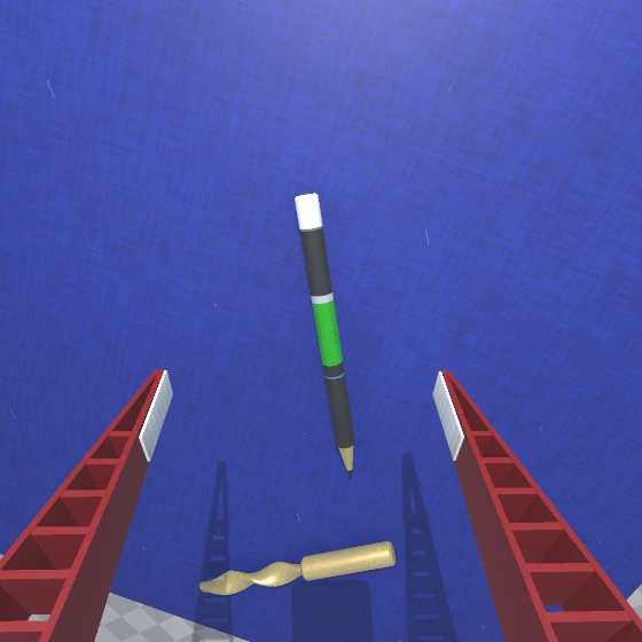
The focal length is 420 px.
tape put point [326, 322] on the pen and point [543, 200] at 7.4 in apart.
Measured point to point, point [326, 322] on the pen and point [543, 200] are 7.4 in apart.
